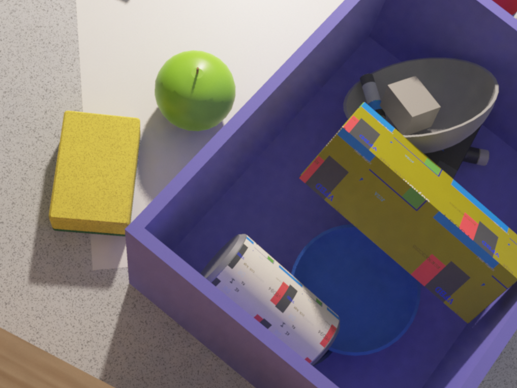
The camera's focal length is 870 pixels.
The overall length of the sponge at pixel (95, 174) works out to 119 millimeters.
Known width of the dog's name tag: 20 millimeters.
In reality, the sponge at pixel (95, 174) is 76 millimeters wide.
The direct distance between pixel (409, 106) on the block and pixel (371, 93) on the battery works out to 55 millimeters.
